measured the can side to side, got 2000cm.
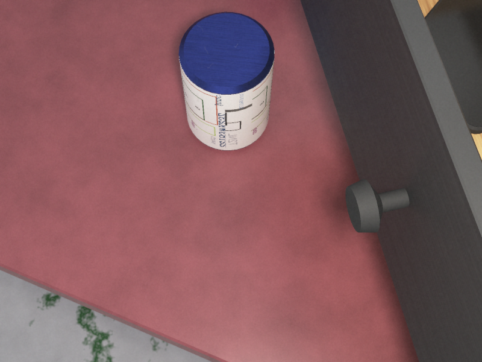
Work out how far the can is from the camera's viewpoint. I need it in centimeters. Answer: 53.3cm.
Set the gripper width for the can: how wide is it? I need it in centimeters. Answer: About 7cm, going by the photo. Is 2000cm a typo?
